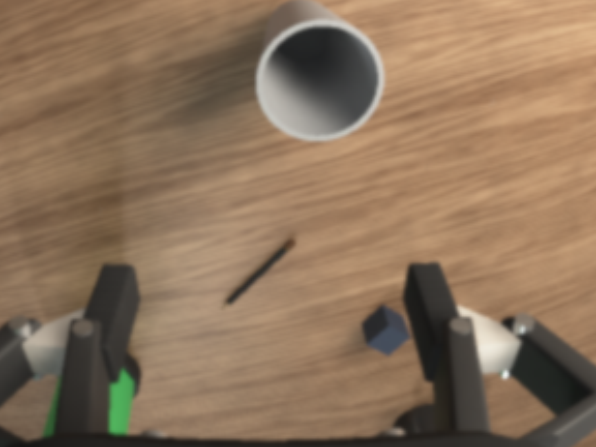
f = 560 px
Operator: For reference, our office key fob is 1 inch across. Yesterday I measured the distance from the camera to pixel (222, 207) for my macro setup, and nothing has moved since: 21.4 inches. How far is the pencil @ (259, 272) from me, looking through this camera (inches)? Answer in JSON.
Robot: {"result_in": 22.9}
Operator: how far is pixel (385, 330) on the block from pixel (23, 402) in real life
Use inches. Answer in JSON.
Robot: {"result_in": 19.9}
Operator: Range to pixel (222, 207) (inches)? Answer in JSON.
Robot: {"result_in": 21.4}
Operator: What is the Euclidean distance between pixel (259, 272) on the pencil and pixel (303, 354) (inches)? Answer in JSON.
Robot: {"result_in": 5.9}
